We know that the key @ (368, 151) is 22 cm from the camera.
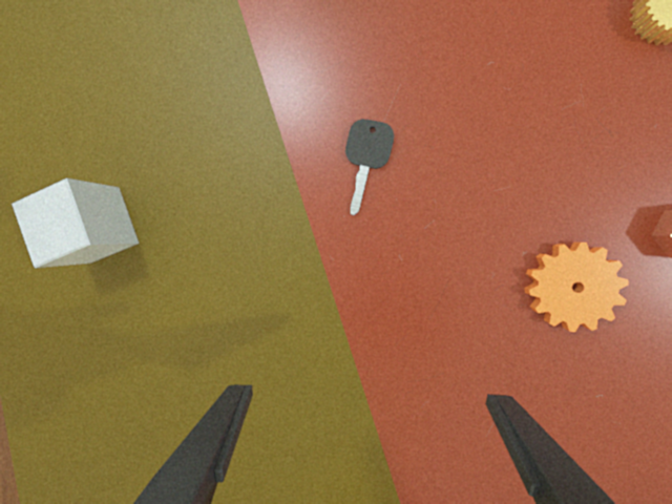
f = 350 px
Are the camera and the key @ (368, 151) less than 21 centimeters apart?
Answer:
no
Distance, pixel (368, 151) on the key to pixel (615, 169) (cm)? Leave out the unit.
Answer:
14.4
